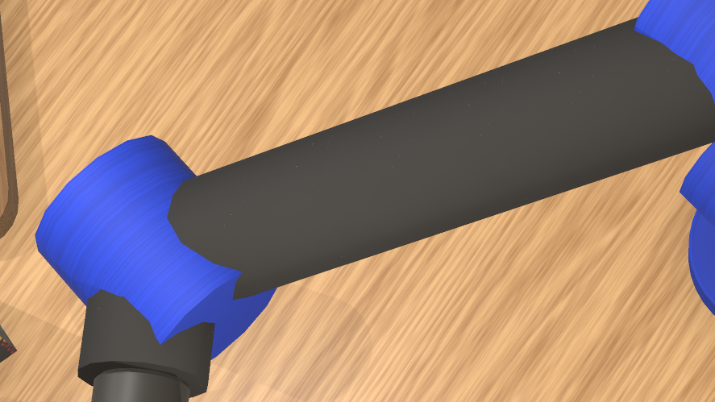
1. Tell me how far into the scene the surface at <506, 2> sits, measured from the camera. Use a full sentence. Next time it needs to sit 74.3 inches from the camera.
The depth of the surface at <506, 2> is 63.2 inches.
